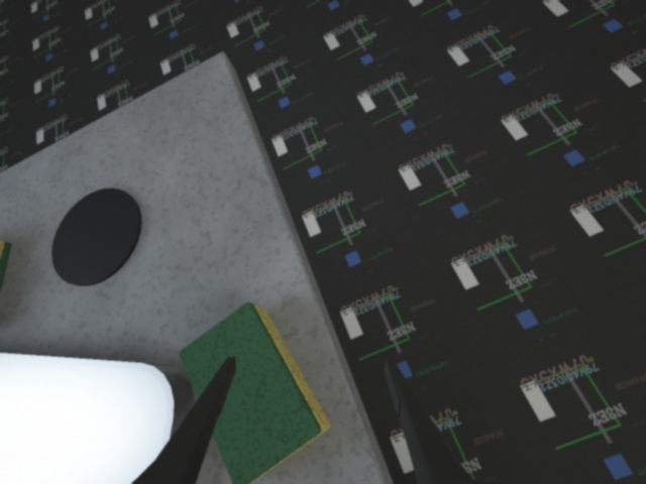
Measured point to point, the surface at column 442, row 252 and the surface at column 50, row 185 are 1.059 m apart.
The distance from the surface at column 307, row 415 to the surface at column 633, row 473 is 1.122 m.
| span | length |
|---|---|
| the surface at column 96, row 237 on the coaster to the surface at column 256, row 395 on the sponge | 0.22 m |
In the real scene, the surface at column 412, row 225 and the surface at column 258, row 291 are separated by 0.953 m, point to point.
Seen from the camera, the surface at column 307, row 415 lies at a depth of 0.213 m.
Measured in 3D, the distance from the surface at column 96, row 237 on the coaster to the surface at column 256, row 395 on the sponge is 0.22 m.
